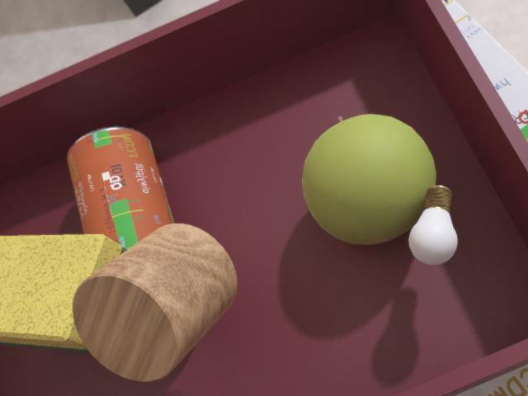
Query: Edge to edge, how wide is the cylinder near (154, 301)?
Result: approx. 5.3 centimeters
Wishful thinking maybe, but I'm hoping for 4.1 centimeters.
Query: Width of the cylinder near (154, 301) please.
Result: approx. 5.3 centimeters
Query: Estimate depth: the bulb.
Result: approx. 29.2 centimeters
